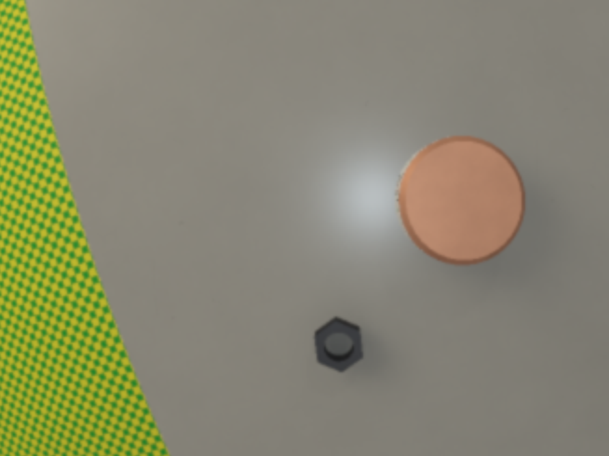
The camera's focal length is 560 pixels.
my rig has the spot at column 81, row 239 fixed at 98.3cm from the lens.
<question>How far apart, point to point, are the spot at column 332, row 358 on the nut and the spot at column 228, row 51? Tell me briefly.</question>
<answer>It comes to 18cm.</answer>
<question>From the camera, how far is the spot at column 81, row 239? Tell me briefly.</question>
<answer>98.3cm, going by the figure you gave.</answer>
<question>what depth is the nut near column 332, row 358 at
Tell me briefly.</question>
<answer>It's 30.1cm away.</answer>
